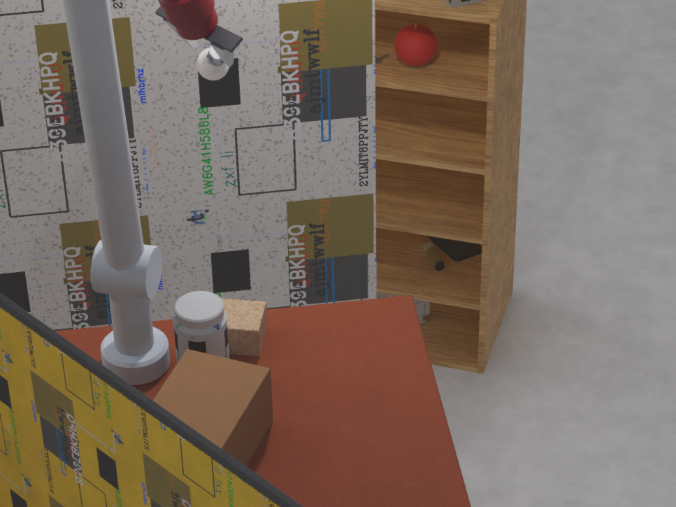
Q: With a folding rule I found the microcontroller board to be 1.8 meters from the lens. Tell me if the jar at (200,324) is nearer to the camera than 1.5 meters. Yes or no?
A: no
